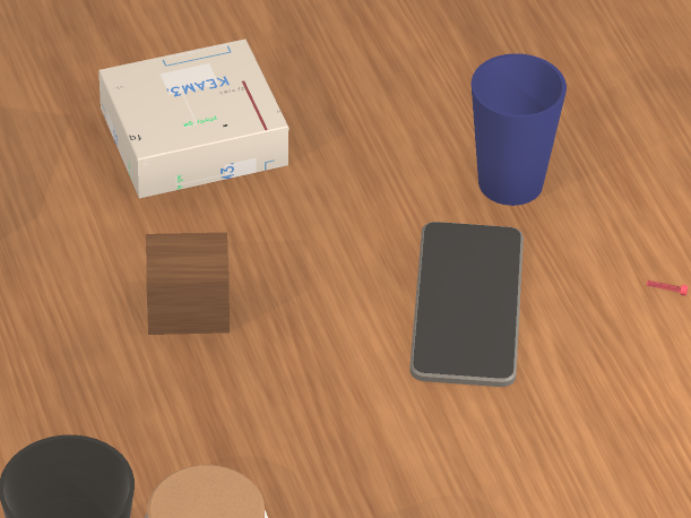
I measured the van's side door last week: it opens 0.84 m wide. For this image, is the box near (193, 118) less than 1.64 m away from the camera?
No.

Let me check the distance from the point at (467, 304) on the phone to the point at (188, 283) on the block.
0.2 m.

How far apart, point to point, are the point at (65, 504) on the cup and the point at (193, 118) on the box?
0.38 m.

